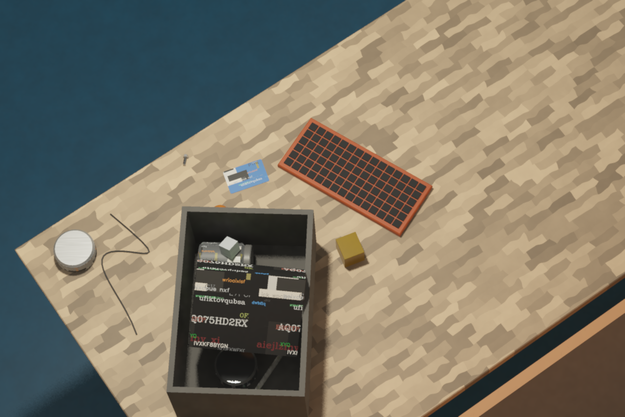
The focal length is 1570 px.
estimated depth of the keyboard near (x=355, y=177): 10.8 feet
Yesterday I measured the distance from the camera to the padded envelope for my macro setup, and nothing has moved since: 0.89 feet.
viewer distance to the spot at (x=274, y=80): 14.2 feet
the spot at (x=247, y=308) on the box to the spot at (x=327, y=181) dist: 1.3 feet
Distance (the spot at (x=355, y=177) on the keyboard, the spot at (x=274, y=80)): 3.7 feet
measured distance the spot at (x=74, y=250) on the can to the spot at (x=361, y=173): 2 feet
